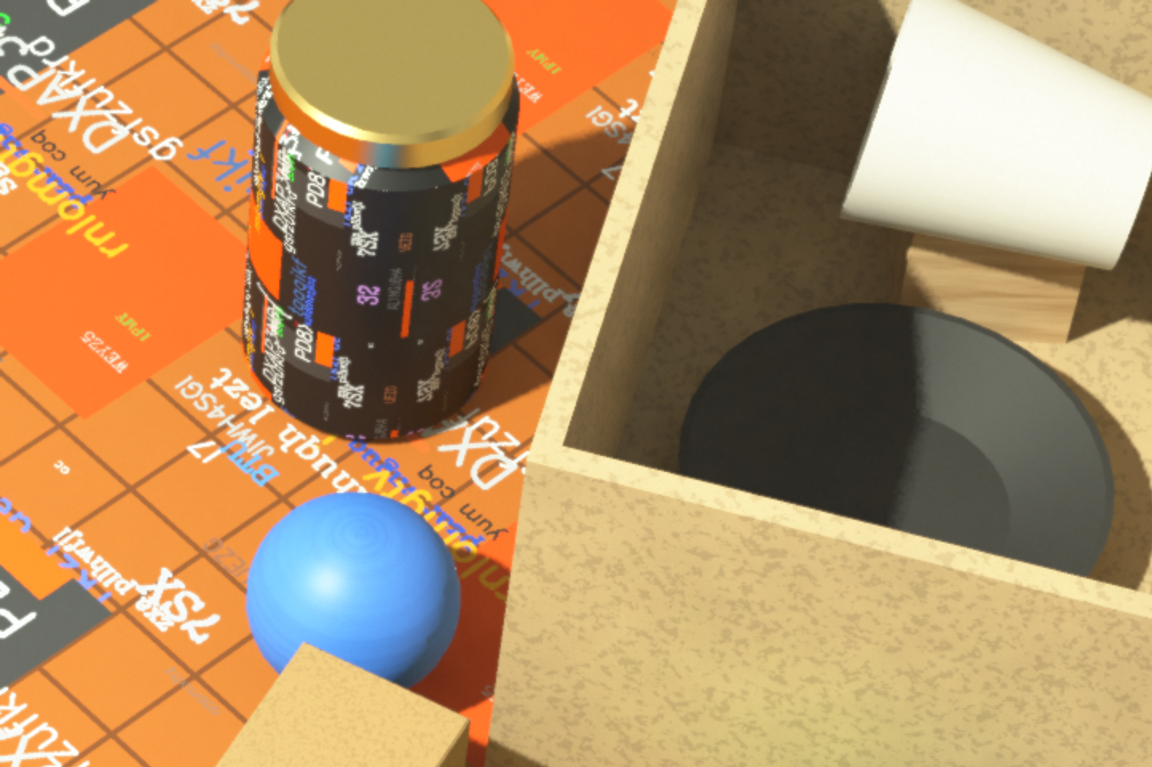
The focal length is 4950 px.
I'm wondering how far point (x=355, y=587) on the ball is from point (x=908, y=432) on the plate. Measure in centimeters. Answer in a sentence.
The distance from point (x=908, y=432) on the plate to point (x=355, y=587) on the ball is 22 centimetres.
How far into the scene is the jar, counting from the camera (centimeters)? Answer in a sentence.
In camera coordinates, the jar has a depth of 154 centimetres.
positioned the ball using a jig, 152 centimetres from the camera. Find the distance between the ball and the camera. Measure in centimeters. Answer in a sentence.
Along the camera's viewing axis, the ball is 152 centimetres out.
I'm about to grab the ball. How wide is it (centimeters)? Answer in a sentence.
In reality, the ball is 7 centimetres wide.
